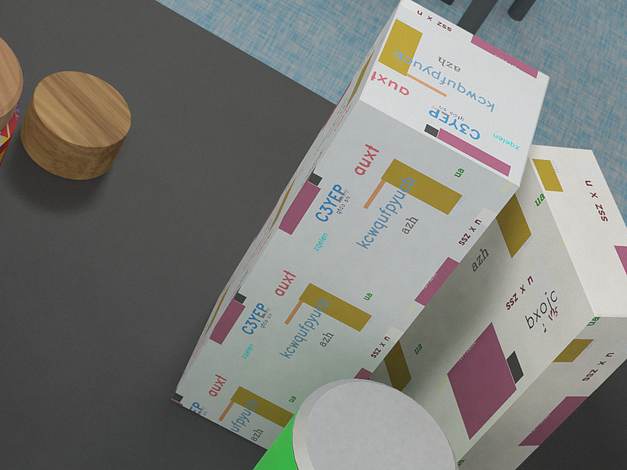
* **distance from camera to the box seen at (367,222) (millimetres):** 588
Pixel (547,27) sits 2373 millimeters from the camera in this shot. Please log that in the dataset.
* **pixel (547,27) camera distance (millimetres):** 2373
